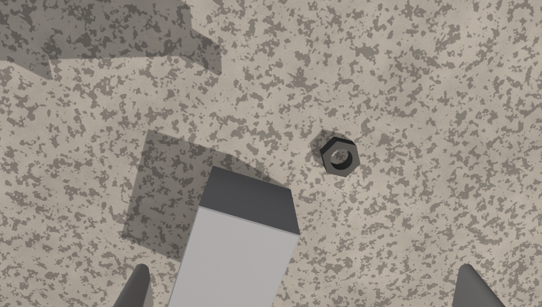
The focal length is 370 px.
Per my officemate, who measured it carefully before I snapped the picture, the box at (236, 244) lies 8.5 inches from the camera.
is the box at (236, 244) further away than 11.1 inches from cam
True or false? False
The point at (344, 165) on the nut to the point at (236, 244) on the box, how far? It comes to 4 inches.
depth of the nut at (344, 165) Depth: 10.6 inches.
